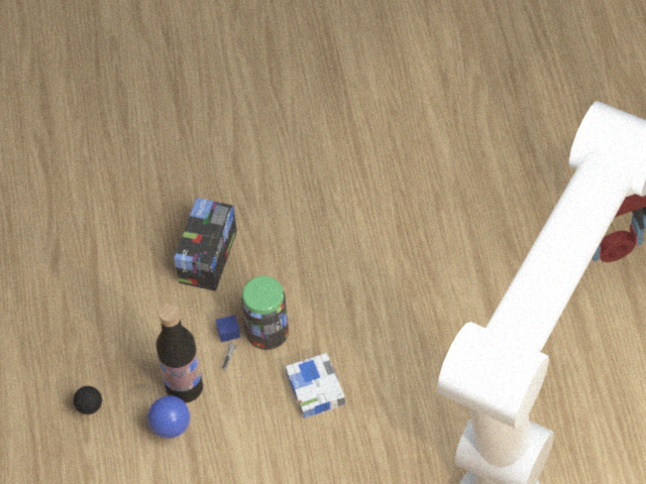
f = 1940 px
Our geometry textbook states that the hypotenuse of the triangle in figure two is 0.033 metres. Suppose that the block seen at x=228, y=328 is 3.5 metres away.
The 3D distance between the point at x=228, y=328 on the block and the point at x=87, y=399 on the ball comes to 0.3 metres.
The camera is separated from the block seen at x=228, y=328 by 3.5 metres.
